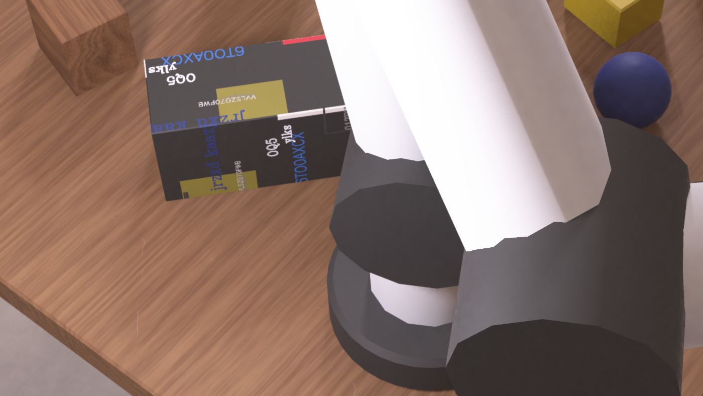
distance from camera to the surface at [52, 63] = 1.094 meters.
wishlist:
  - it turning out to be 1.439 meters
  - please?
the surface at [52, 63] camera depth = 1.094 meters.
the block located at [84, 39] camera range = 1.046 meters.
